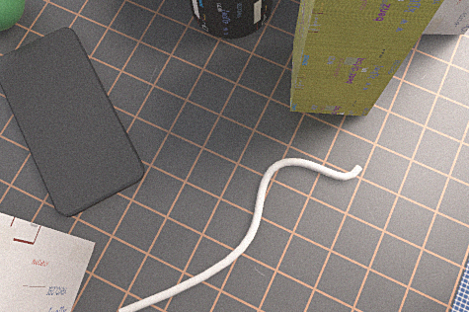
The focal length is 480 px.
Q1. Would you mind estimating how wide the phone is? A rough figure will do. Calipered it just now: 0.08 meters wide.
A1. The physical width of the phone comes out to 0.08 meters.

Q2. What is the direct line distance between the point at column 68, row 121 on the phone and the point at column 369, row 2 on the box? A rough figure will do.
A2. The Euclidean distance from the point at column 68, row 121 on the phone to the point at column 369, row 2 on the box measures 0.28 meters.

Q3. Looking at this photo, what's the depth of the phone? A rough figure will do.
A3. The distance from the camera to the phone is 0.42 meters.

